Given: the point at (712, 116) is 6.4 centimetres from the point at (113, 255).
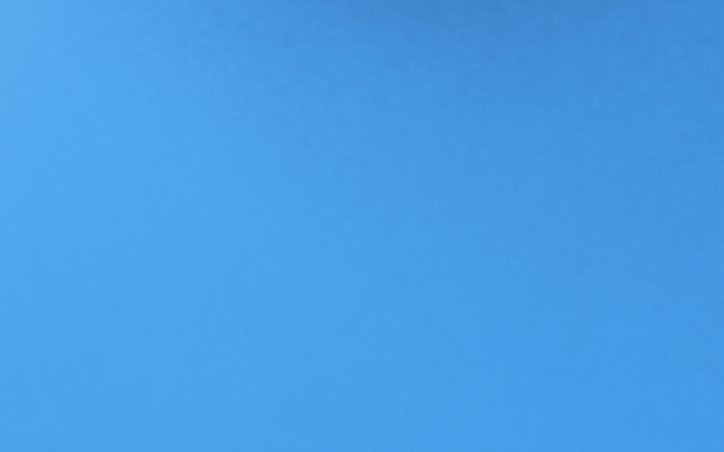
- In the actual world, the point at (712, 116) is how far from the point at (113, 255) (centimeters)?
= 6.4
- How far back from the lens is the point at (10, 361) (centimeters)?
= 16.5
